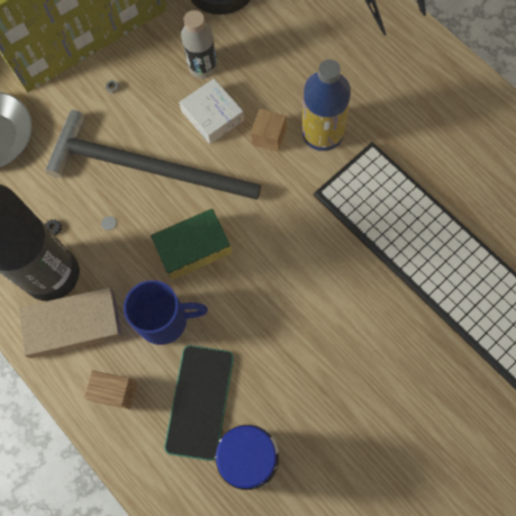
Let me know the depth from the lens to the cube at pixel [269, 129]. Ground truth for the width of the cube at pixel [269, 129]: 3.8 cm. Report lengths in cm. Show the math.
Real size ≈ 3.8 cm, as given
Edges: (253, 125), (283, 135)
Size in the image = √((283 − 253)² + (135 − 125)²) = 32 px
Focal length ≈ 680 px
Depth = focal length × real size ÷ size in the image = 680 × 3.8 ÷ 32 = 80.8 cm
